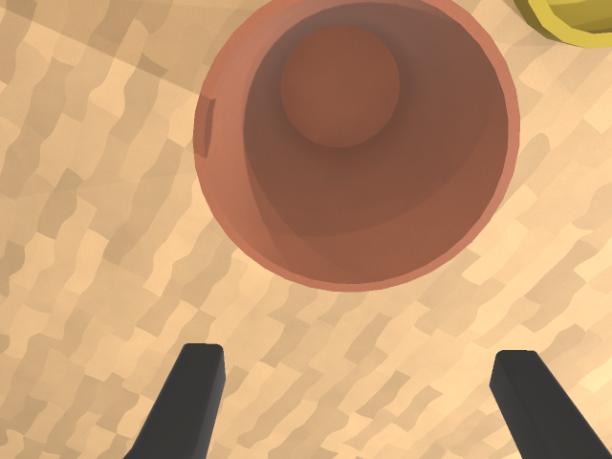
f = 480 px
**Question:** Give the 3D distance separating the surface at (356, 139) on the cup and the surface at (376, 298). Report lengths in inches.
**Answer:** ~3.8 in.

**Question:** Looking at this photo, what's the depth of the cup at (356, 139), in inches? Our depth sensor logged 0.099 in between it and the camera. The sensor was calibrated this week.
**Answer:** 0.099 in can't be right. It looks like about 9 in.

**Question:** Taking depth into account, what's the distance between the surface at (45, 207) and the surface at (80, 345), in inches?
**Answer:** ~3.7 in.

